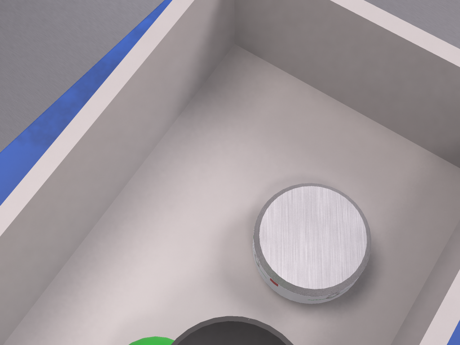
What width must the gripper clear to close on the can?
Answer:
8 cm
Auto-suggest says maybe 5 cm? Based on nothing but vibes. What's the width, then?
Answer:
8 cm
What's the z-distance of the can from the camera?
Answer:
47 cm
